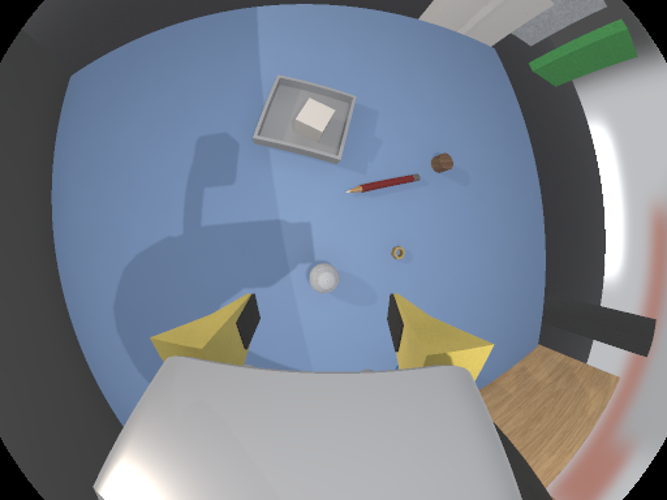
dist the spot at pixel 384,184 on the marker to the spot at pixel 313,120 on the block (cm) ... 14.6
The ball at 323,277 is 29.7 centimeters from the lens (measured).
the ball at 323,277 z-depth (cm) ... 29.7
